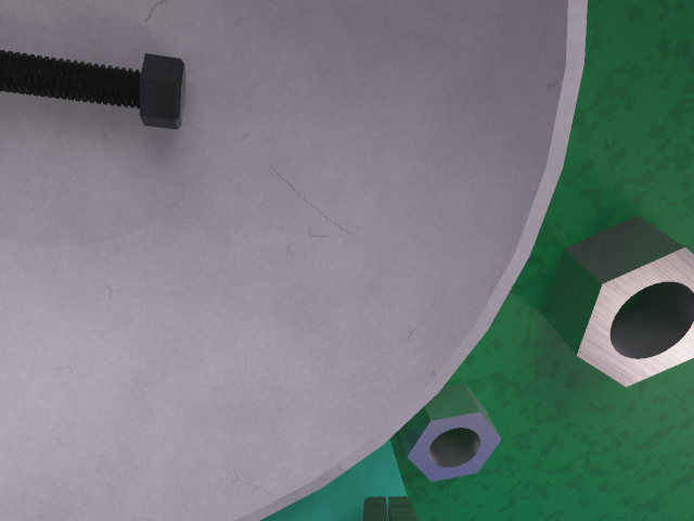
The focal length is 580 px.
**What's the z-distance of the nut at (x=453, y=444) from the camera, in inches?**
Looks like 7.3 inches.

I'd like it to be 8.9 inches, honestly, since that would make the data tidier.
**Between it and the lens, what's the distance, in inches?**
7.3 inches.

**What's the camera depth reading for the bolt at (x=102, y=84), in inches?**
Close to 4.4 inches.

